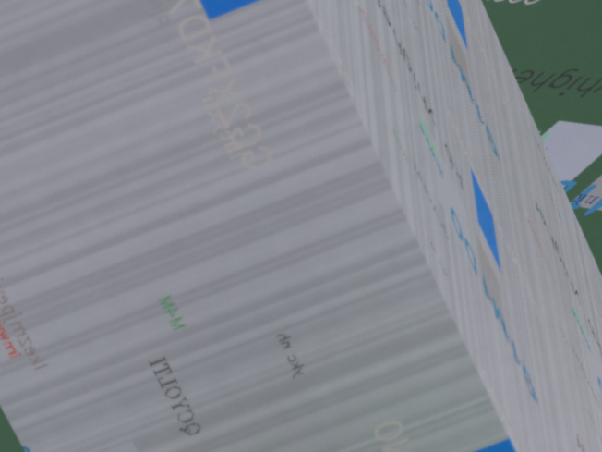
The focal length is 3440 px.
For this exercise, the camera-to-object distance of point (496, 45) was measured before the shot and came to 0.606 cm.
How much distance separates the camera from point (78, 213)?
0.417 m

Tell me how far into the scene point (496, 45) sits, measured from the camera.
Roughly 0.606 m. The 0.606 cm figure must have the wrong number or unit.

